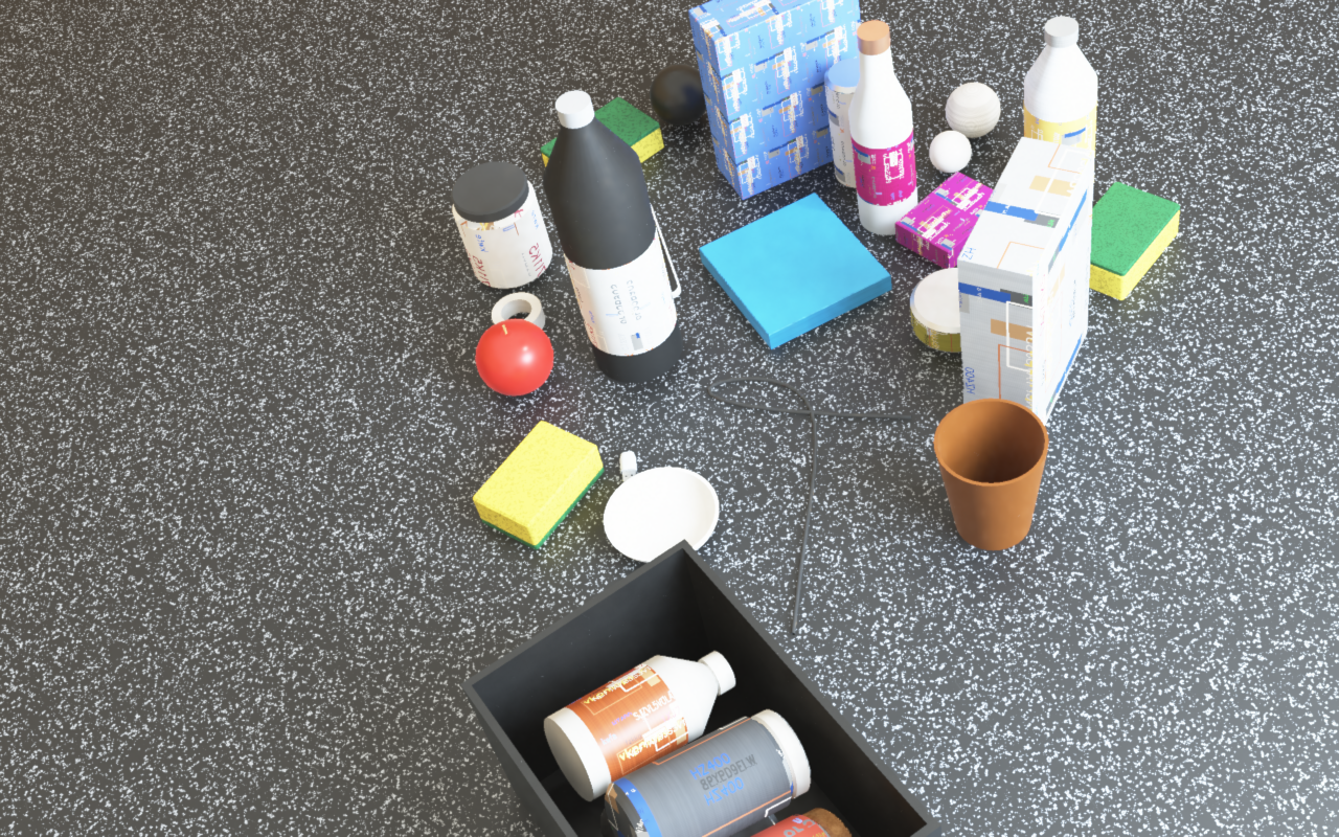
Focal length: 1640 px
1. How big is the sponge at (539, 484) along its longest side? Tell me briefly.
Maybe 0.11 m.
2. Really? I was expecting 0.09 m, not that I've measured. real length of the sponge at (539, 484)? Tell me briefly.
Roughly 0.11 m at its longest.
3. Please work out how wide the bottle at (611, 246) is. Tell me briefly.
About 0.09 m across.
